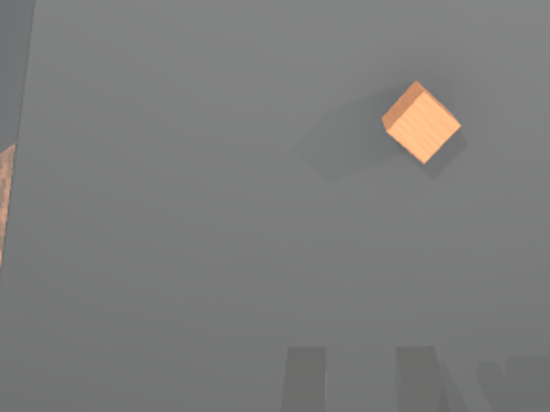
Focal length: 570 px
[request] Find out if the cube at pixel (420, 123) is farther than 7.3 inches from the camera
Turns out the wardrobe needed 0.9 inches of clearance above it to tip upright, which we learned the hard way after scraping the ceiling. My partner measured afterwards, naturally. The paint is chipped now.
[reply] Yes.
